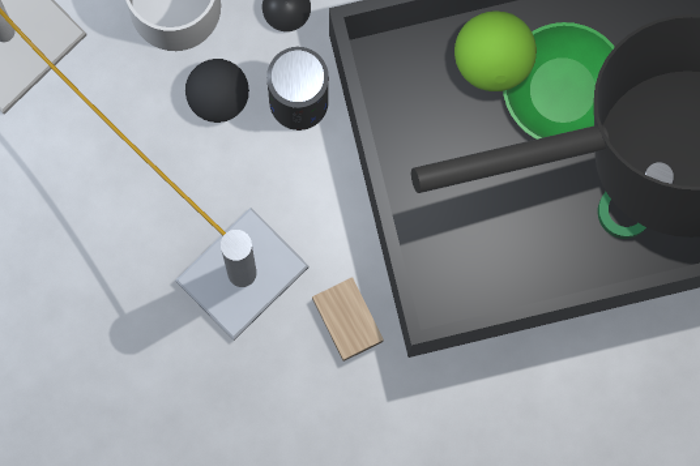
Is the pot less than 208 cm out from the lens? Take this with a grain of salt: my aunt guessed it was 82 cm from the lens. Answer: Nope
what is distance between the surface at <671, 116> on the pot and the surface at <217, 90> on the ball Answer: 40 cm
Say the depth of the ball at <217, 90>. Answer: 303 cm
